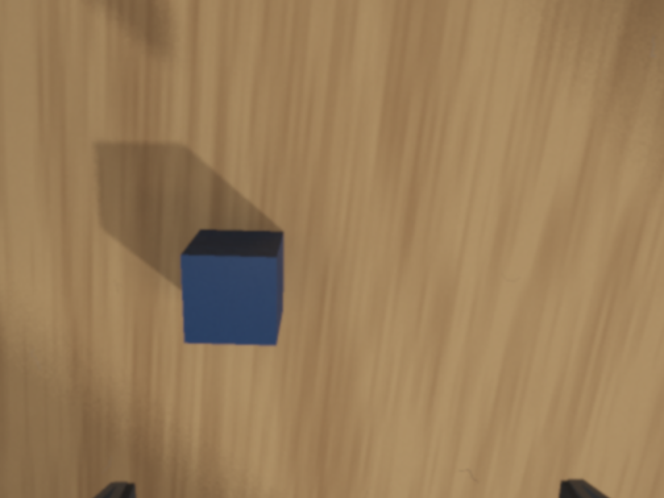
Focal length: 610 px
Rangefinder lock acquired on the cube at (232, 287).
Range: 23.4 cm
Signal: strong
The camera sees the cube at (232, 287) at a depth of 23.4 cm.
